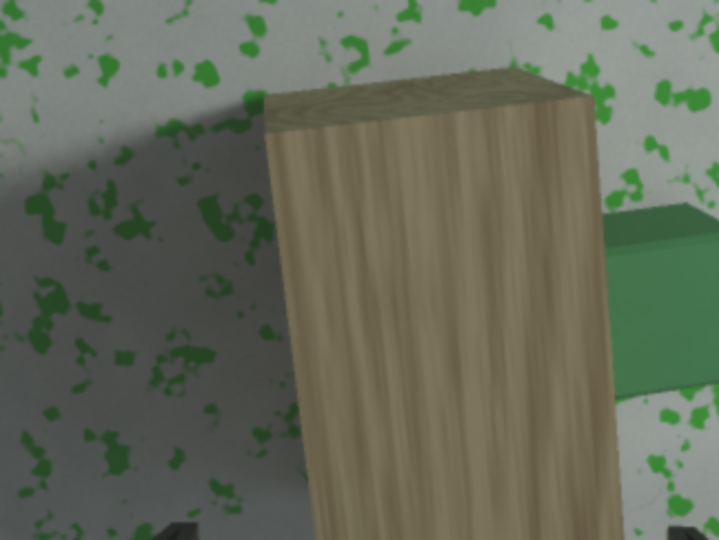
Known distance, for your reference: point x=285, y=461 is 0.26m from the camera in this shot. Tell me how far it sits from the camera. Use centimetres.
26 centimeters
